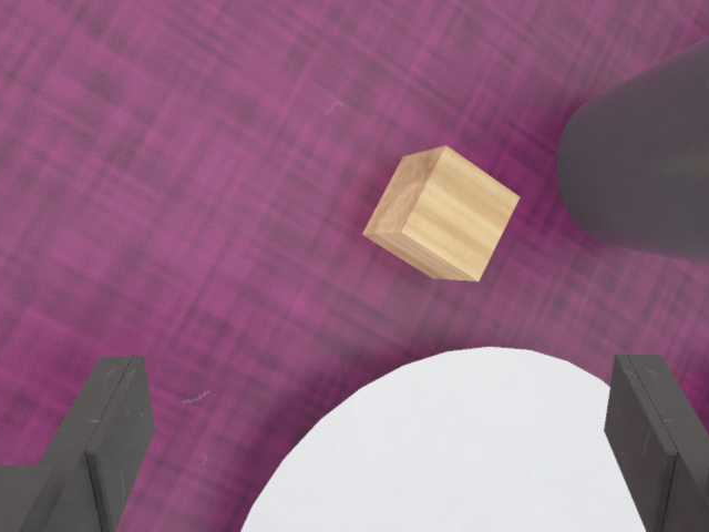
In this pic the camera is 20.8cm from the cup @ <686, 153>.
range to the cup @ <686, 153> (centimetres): 20.8
